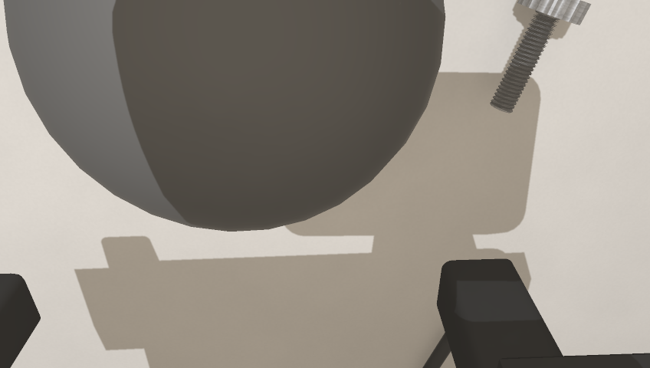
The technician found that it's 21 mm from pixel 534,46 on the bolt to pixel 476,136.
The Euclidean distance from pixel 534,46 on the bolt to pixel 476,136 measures 21 mm.
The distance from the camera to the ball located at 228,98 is 39 mm.
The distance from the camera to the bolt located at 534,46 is 82 mm.
